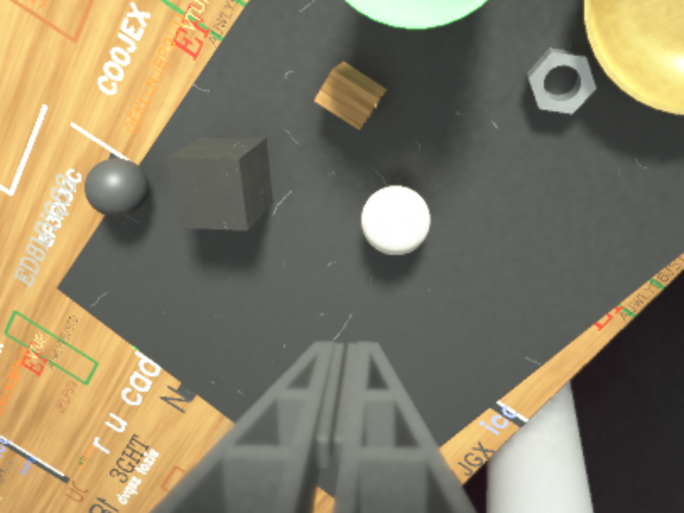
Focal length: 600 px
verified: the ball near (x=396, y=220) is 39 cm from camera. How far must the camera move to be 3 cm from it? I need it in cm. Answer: 36
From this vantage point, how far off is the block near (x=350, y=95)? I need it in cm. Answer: 37.3
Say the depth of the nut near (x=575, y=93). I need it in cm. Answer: 35.5
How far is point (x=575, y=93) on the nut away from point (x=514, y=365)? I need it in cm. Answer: 22
